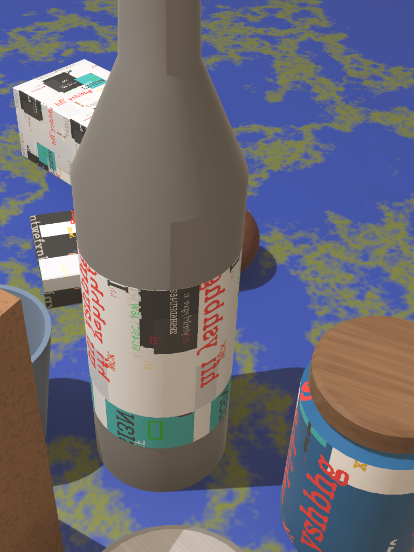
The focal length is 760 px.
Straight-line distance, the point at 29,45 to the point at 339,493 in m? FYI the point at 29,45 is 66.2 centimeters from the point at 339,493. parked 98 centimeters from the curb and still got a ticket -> 0.662 metres
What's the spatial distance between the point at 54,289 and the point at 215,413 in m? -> 0.173 metres
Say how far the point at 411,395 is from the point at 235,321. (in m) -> 0.093 metres
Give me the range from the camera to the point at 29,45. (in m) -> 0.838 metres
